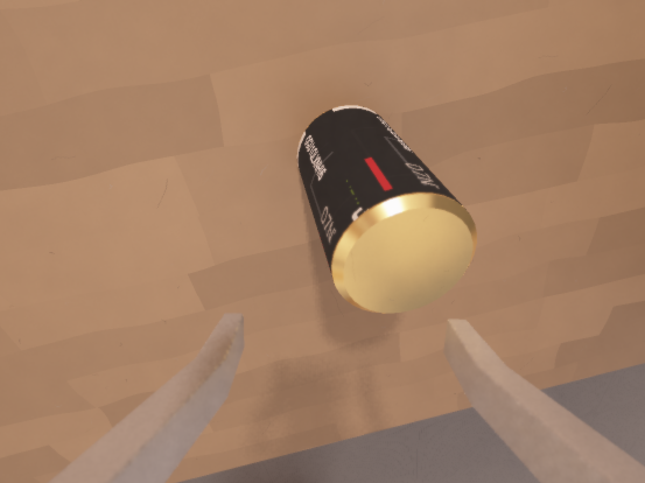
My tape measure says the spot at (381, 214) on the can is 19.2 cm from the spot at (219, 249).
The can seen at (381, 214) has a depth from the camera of 17 cm.
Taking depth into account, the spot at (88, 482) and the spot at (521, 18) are 32.2 cm apart.
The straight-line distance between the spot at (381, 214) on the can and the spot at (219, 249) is 19.2 cm.
